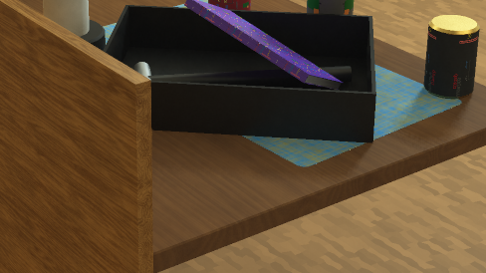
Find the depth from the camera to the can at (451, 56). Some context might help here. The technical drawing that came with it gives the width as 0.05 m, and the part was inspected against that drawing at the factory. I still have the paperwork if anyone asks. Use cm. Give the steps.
Physical size ~ 5.0 cm (given)
Edges: (427, 54), (476, 58)
Size in pixels = sqrt((476 - 427)**2 + (58 - 54)**2) = 49 px
Focal length ~ 1180 px
Depth = focal length * physical size / size in pixels = 1180 * 5.0 / 49 = 120.4 cm
